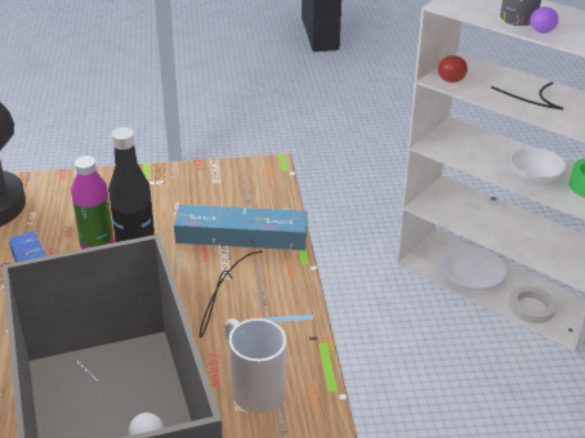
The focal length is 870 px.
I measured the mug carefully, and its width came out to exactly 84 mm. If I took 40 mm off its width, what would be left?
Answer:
44 mm.
